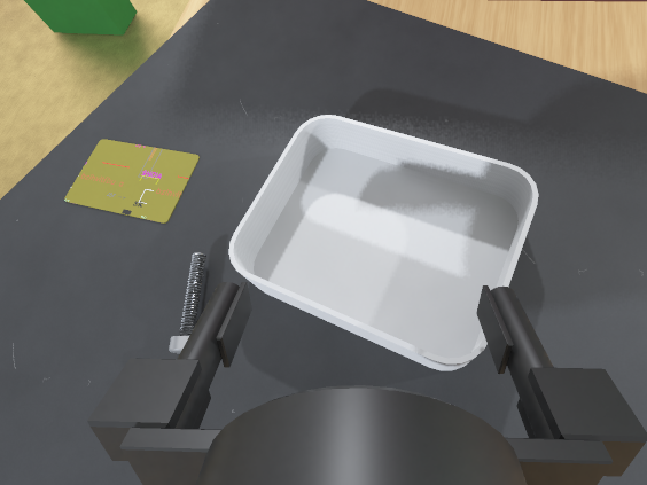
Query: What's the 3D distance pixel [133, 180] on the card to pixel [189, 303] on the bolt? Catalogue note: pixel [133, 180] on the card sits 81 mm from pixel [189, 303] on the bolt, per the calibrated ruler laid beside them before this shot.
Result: 81 mm
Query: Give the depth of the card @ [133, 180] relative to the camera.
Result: Approximately 198 mm
